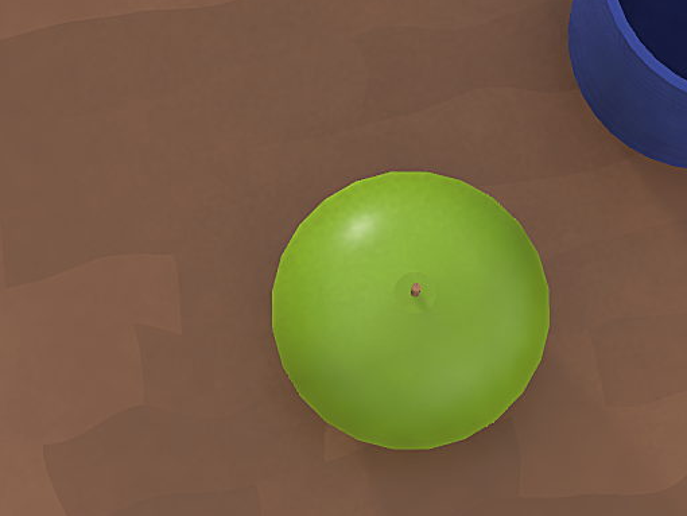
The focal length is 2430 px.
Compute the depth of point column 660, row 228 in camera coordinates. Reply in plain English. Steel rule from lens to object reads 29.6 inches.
The camera is separated from point column 660, row 228 by 29.6 inches.
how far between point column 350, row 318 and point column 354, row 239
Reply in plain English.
As the crow flies, point column 350, row 318 to point column 354, row 239 is 0.9 inches.
